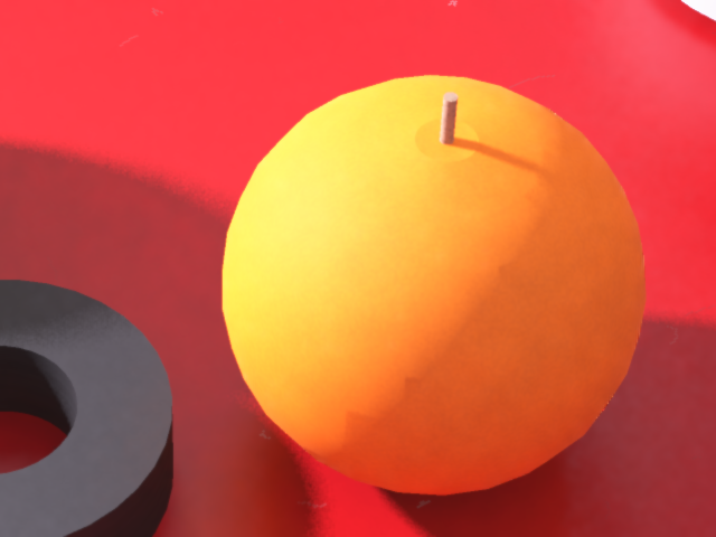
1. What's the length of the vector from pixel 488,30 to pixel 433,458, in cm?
16.2 centimeters
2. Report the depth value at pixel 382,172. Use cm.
42.2 centimeters
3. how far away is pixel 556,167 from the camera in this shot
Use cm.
42.8 centimeters
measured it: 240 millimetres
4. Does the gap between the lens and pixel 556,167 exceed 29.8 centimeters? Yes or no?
No
